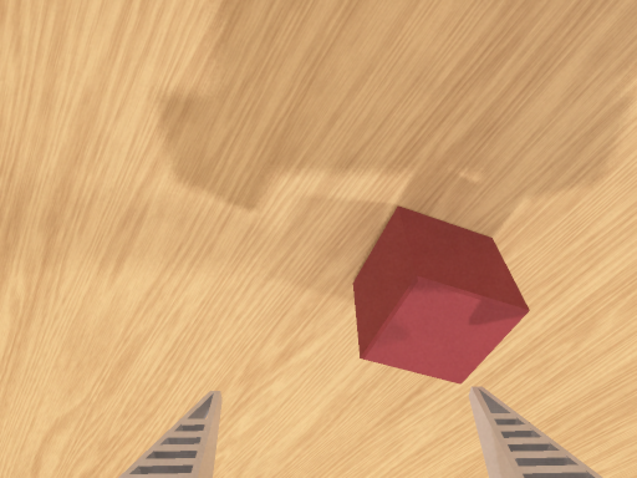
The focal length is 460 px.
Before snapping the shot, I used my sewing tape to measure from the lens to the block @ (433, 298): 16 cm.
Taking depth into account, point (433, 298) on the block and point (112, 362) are 18.4 cm apart.
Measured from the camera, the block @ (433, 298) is 16 cm away.
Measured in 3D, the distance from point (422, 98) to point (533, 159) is 5.2 cm.
